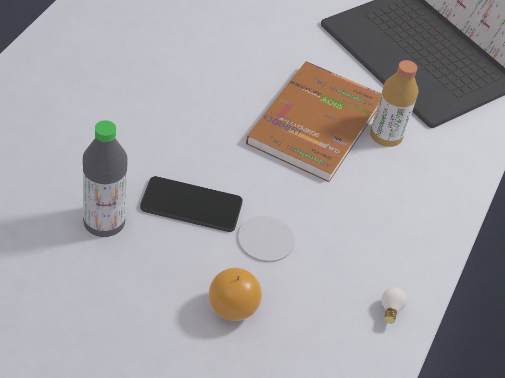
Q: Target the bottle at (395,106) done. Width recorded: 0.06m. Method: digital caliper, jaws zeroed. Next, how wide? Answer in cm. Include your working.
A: Actual size: about 6.0 cm (your figure)
There's nothing to calculate: the width is 6.0 cm.
